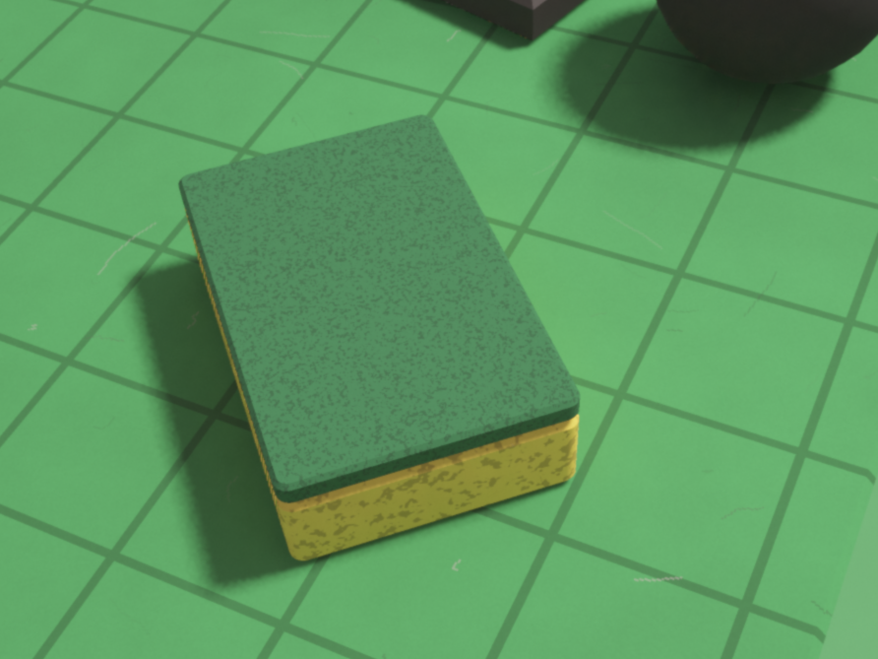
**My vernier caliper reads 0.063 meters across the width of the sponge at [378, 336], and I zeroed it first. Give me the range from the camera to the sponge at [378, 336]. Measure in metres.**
0.261

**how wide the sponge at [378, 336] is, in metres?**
0.063

